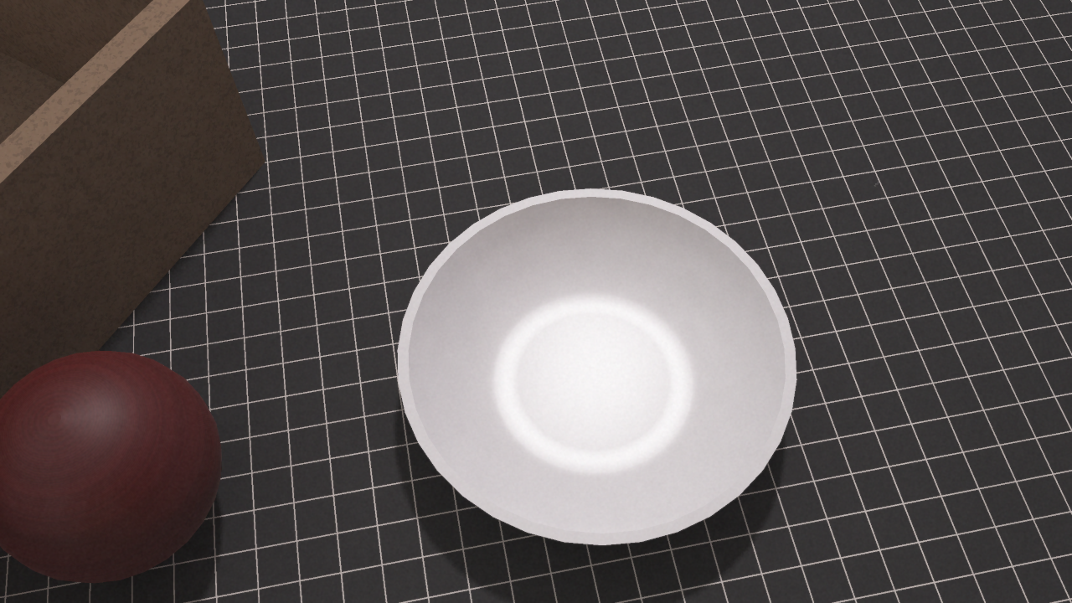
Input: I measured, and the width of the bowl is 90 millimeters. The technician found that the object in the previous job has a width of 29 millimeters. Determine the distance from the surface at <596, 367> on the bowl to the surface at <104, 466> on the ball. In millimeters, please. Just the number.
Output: 112
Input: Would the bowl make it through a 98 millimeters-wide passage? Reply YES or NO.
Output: YES.
